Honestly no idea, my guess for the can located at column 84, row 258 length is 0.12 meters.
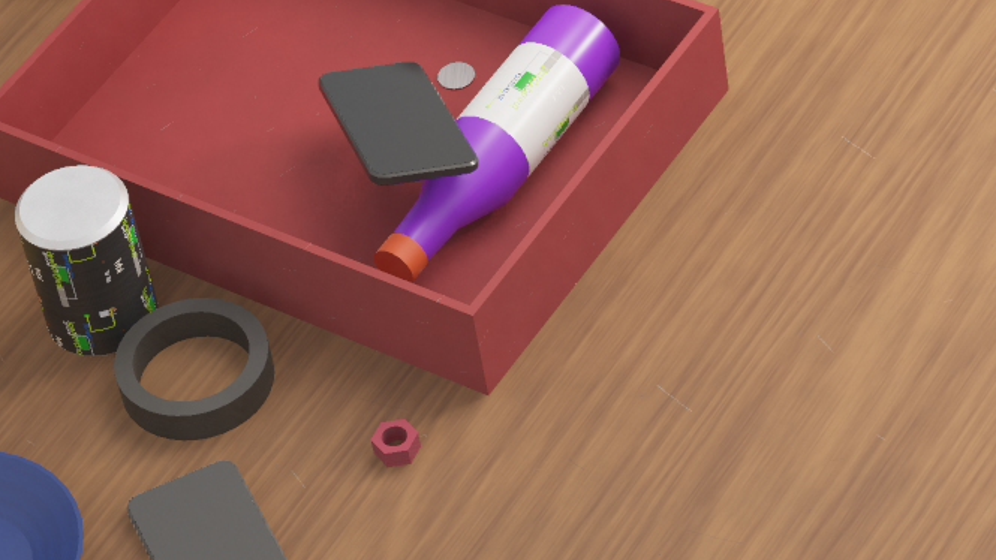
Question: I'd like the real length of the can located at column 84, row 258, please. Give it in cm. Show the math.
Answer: Distance from the camera ≈ 252.5 cm
Endpoints: (60, 170), (114, 352)
Size in pixels = √((114 − 60)² + (352 − 170)²) = 190 px
Focal length ≈ 3930 px
True size = distance from the camera × size in pixels / focal length = 252.5 × 190 / 3930 = 12.2 cm
